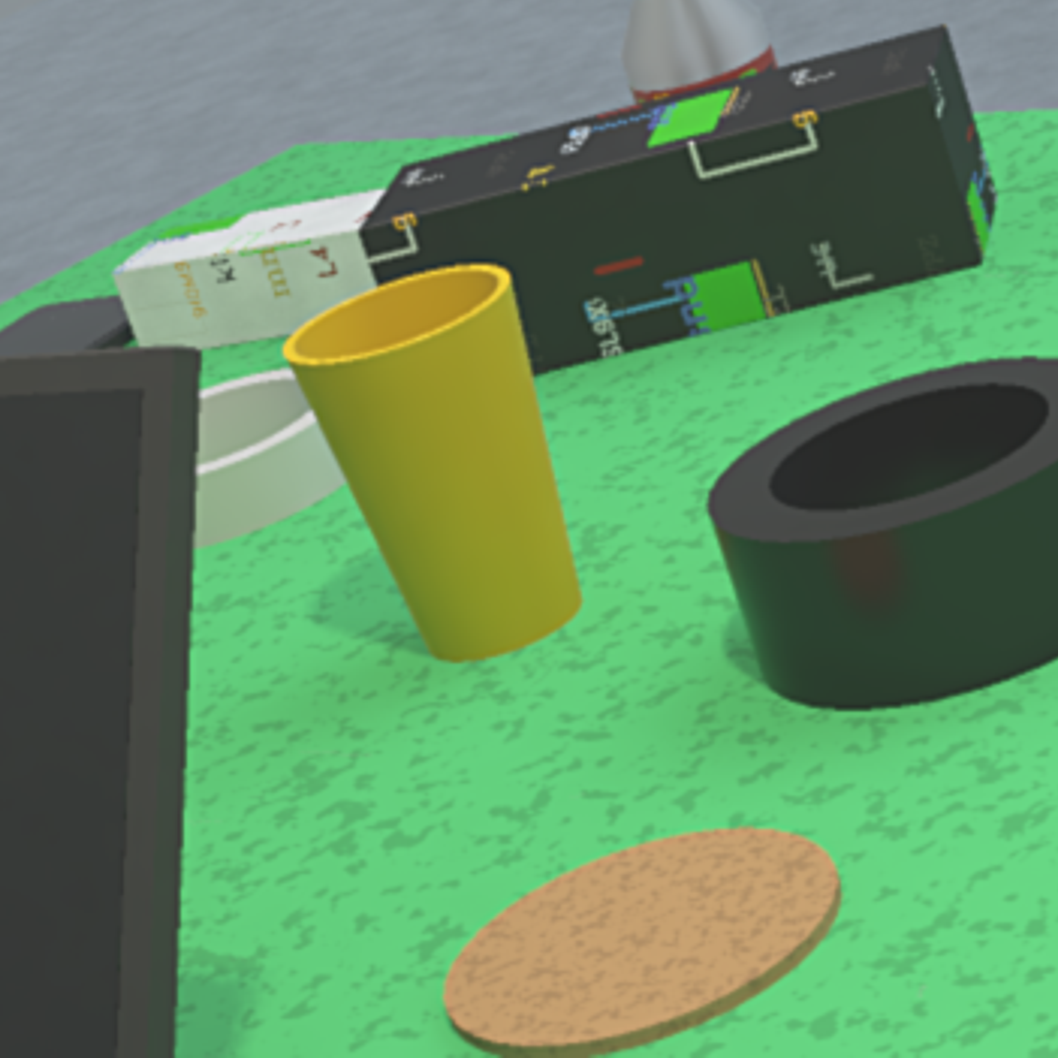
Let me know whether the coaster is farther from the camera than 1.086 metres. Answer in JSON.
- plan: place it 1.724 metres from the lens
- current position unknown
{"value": false}

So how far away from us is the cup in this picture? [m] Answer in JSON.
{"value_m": 1.093}

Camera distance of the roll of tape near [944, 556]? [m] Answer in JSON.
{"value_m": 0.986}

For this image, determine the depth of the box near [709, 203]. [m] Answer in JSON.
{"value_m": 1.322}

